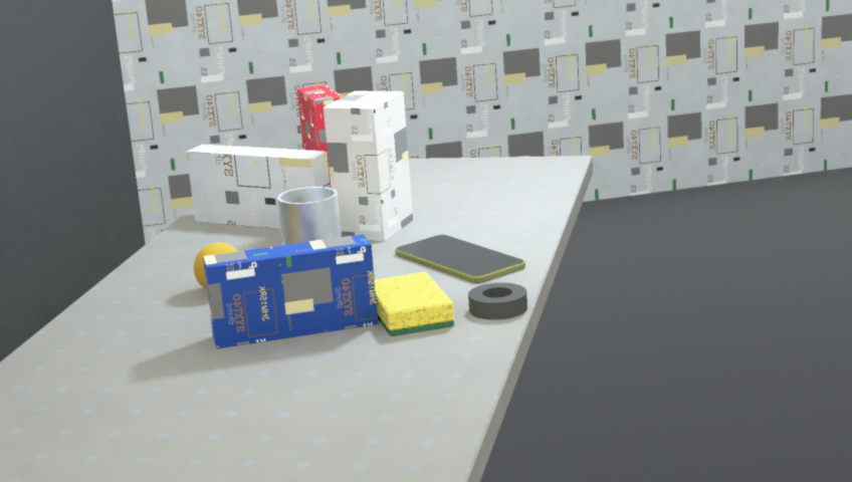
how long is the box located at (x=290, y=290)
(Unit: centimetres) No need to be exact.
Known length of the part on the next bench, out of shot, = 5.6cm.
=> 17cm
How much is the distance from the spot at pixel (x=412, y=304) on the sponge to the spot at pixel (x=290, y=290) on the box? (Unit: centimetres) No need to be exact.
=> 12cm
